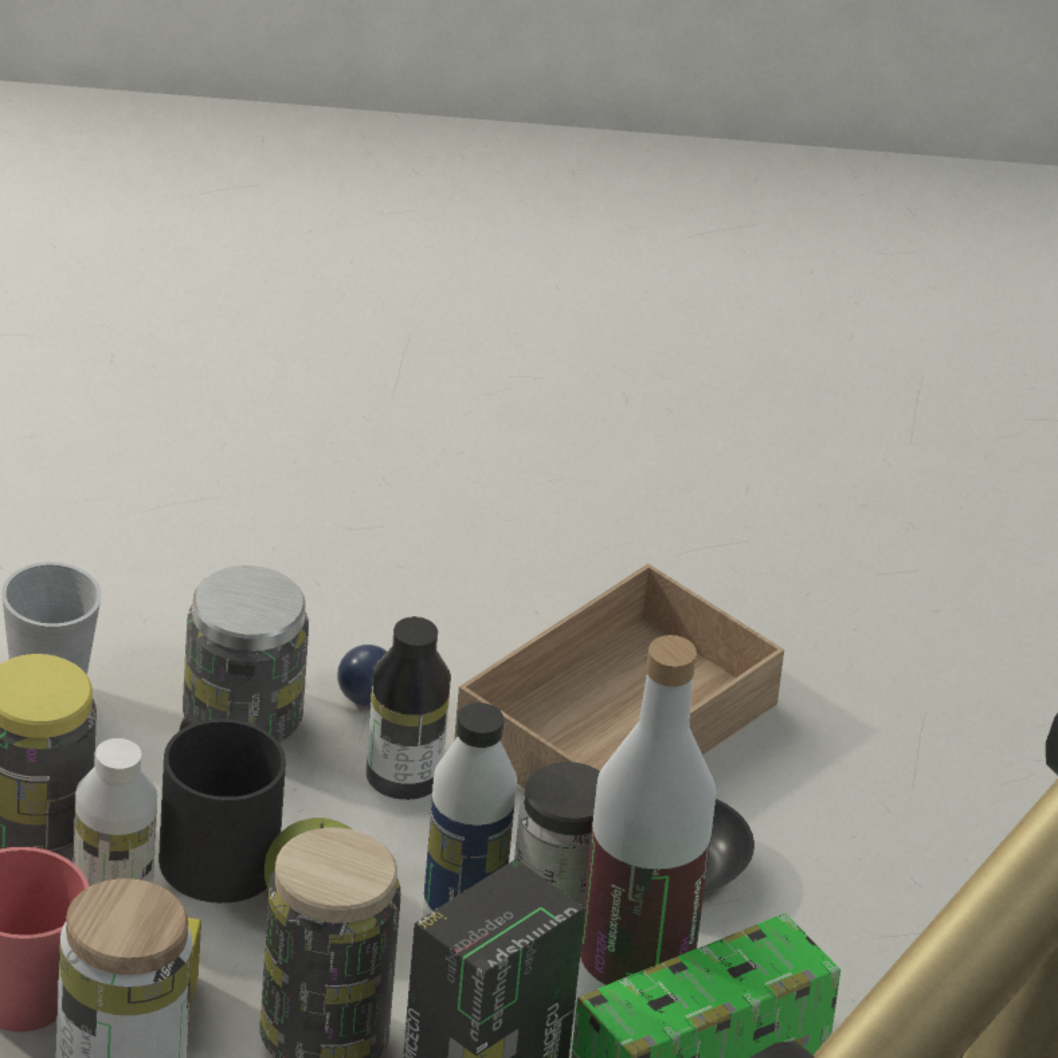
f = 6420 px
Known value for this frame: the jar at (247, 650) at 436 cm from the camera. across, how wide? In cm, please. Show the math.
Distance = 436.0 cm (given)
Opposite edges: (186, 648), (307, 656)
Size in pixels = √((307 - 186)² + (656 - 648)²) = 121 px
Actual size = distance · size in pixels / focal length = 436.0 · 121 / 6420 = 8.2 cm
